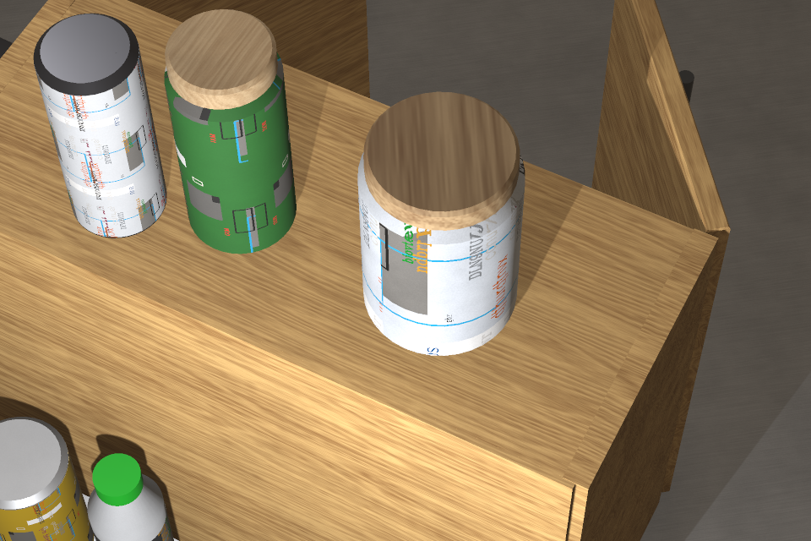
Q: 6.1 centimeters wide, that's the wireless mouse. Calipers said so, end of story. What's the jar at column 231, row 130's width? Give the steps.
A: Depth ≈ 98.5 cm
Edge pixels: (174, 138), (288, 125)
Size in pixels = √((288 − 174)² + (138 − 125)²) = 115 px
Focal length ≈ 1920 px
Actual size = depth × size in pixels / focal length = 98.5 × 115 / 1920 = 5.9 cm
